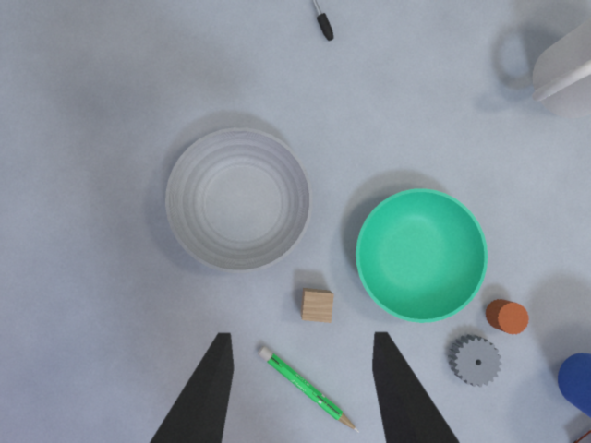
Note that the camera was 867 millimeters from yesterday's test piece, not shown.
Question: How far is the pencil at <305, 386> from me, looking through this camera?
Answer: 347 millimeters

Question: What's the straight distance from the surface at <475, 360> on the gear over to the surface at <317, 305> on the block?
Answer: 155 millimeters

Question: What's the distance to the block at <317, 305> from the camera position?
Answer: 335 millimeters

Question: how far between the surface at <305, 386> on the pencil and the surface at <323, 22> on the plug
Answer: 338 millimeters

